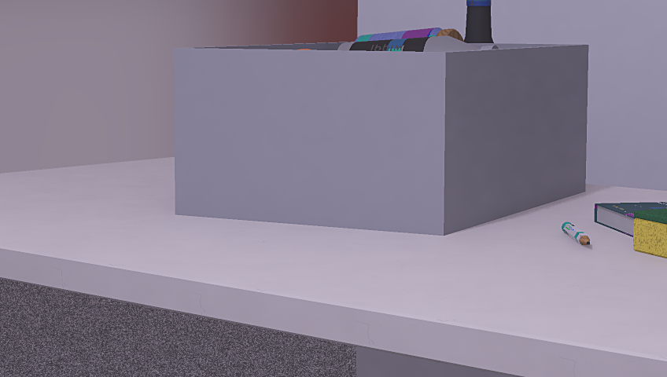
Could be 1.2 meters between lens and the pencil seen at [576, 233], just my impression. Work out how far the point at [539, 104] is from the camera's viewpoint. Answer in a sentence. The point at [539, 104] sits about 1.61 meters away.
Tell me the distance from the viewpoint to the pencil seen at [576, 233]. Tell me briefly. Close to 1.37 meters.
